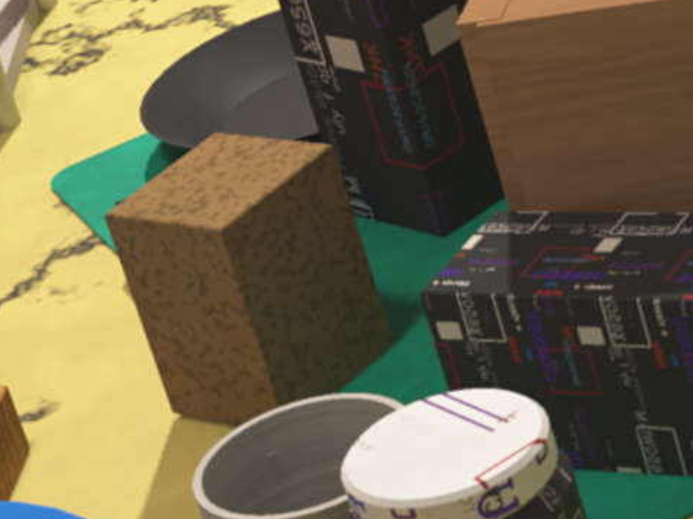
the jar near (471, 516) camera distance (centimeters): 107
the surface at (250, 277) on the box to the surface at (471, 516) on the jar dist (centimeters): 31.7
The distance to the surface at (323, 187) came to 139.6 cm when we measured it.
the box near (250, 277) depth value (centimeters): 137
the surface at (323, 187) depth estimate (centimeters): 139.6
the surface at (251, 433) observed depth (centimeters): 121.7
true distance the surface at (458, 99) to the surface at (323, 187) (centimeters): 12.9
